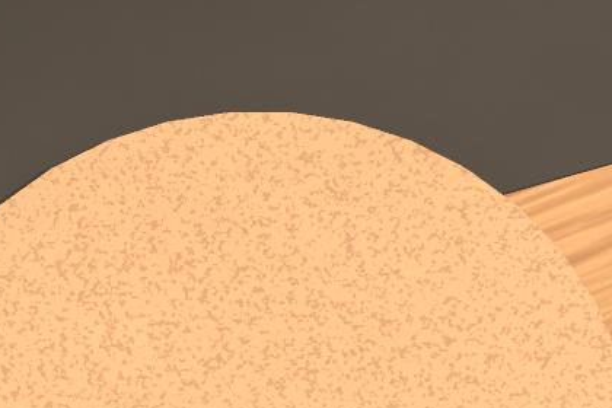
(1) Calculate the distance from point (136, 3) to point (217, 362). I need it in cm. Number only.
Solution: 6.2
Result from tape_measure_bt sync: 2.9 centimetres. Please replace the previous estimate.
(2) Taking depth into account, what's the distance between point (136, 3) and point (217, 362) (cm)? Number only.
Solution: 2.9
